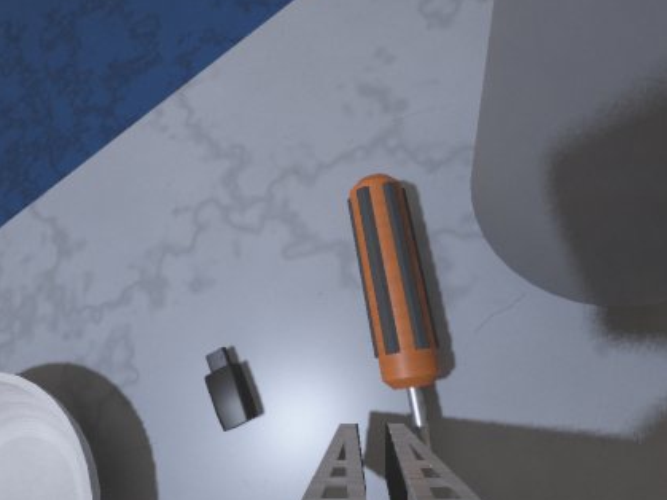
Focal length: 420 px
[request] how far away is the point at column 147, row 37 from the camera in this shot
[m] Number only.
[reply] 1.459
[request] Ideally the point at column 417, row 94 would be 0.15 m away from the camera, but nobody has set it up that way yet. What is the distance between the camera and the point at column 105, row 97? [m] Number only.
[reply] 1.436
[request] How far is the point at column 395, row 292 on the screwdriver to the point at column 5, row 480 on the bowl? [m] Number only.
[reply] 0.166
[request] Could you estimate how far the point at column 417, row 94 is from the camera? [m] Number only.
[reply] 0.16
